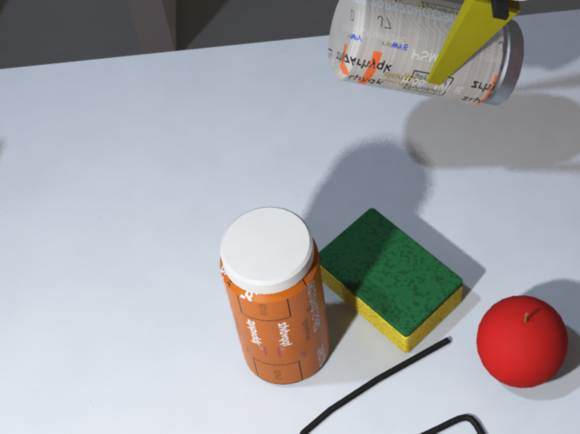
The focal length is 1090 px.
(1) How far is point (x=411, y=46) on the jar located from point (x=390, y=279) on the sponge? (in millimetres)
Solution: 179 millimetres.
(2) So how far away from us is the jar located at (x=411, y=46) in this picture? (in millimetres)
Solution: 805 millimetres.
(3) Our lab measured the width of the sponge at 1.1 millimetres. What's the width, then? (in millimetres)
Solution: 1.1 millimetres can't be right. It looks like about 69 millimetres.
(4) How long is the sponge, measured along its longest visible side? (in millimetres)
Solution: 103 millimetres.
